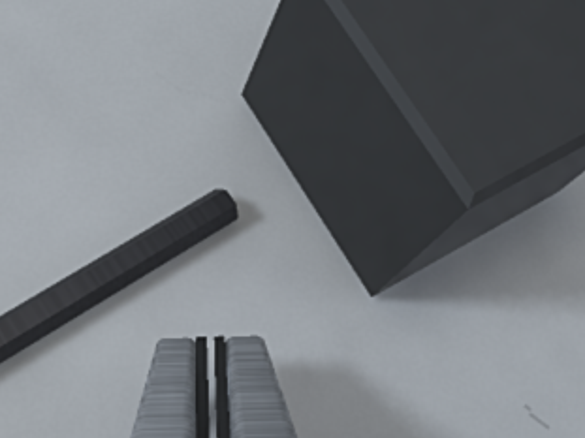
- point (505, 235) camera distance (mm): 183
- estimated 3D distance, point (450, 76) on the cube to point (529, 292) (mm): 56
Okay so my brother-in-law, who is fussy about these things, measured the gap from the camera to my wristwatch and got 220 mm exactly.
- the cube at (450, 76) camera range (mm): 140
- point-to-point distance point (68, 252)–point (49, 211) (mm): 8
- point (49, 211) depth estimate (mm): 164
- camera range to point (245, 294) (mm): 167
